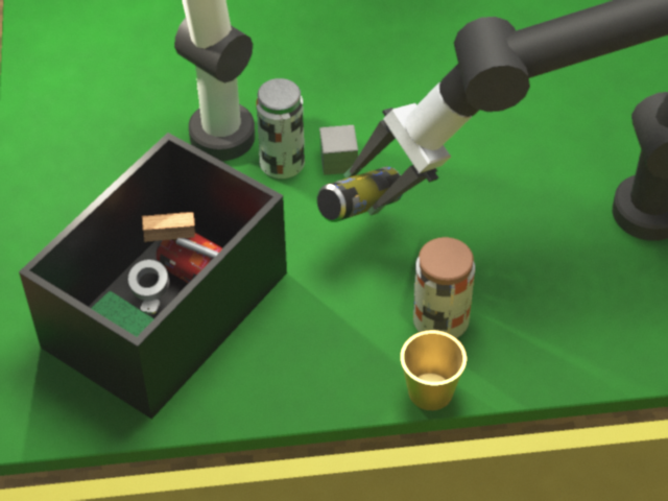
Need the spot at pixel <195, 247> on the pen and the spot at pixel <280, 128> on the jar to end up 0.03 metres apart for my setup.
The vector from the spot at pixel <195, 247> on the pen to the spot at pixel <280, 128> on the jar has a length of 0.23 metres.
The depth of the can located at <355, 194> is 1.98 metres.
